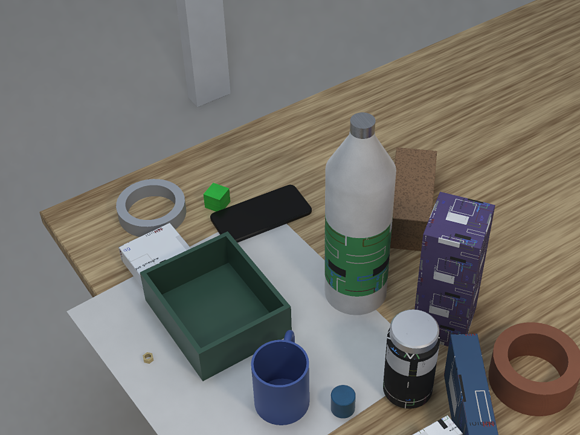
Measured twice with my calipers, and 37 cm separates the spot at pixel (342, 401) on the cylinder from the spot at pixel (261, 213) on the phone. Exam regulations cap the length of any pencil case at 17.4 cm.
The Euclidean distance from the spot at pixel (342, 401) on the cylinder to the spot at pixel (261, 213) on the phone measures 37 cm.
